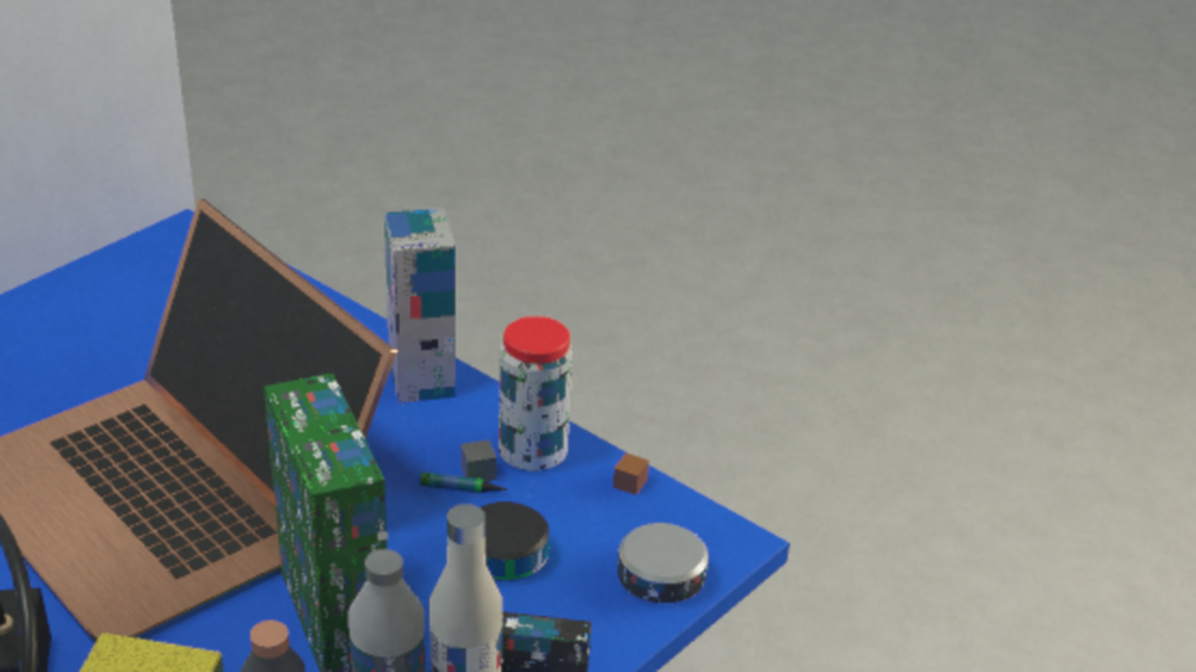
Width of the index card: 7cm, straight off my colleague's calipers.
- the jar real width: 7cm
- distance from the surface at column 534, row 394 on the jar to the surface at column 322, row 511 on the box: 37cm
